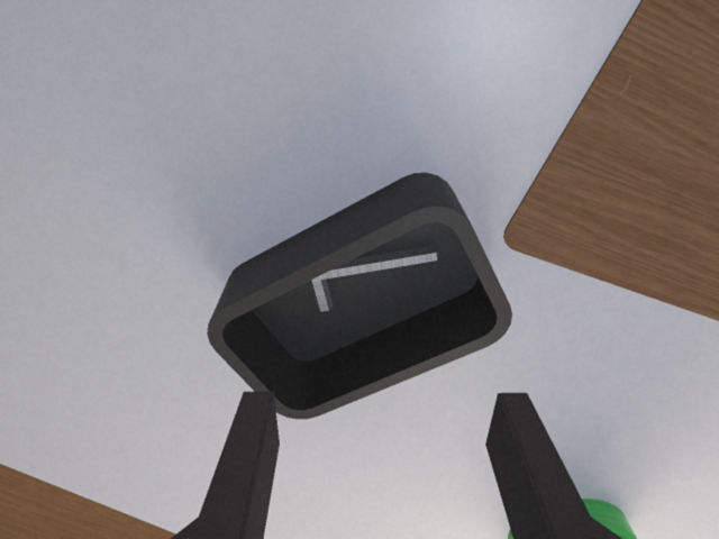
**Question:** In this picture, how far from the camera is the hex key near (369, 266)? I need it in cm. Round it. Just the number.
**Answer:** 21

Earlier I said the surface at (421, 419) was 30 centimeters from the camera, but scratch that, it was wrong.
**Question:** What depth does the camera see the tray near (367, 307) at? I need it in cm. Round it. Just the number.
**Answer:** 23

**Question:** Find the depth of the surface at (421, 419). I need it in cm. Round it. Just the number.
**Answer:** 28

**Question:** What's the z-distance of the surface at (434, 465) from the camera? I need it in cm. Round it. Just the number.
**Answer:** 30

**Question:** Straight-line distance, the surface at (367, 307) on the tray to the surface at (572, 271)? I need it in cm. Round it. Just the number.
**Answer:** 10

